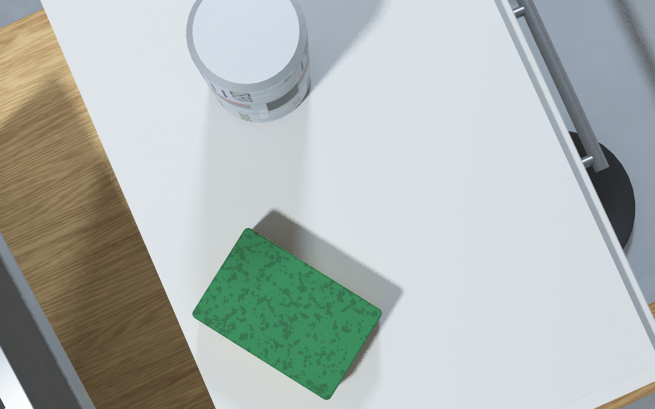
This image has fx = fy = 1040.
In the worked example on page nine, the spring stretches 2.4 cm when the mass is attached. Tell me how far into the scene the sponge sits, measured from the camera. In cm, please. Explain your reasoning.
Real size ~ 6.5 cm
Opposite edges: (259, 358), (315, 269)
Size in pixels = sqrt((315 - 259)**2 + (358 - 269)**2) = 105 px
Depth = focal length * real size / size in pixels = 1040 * 6.5 / 105 = 64.4 cm
